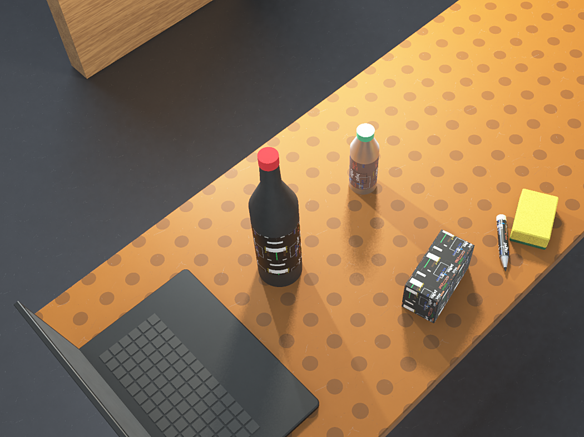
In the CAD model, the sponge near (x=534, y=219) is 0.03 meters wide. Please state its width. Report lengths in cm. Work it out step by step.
Real size ≈ 3.0 cm (given)
No estimate is needed, so the answer is 3.0 cm.
